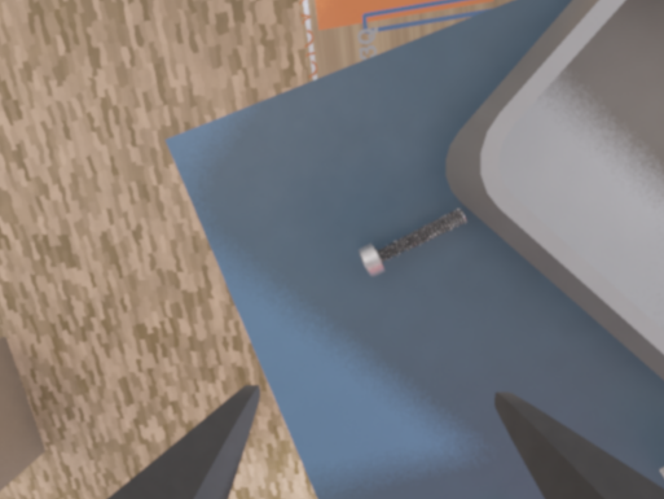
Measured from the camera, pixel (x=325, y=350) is 22.9 centimeters away.
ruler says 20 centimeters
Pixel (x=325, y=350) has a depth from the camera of 20 centimeters.
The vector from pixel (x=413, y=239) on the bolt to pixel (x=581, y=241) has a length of 9 centimeters.
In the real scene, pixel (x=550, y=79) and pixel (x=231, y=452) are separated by 15.2 centimeters, point to point.
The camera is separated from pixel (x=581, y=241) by 17.8 centimeters.
